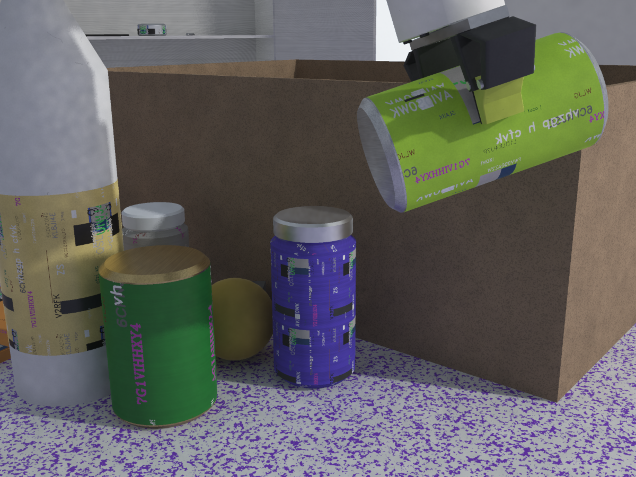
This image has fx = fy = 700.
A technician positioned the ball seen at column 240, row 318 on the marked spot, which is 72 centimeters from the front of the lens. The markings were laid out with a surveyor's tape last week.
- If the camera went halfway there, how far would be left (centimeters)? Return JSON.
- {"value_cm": 36}
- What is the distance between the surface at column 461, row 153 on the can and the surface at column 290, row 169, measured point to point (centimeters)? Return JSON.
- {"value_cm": 37}
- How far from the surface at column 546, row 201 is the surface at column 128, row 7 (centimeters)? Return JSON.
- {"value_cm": 279}
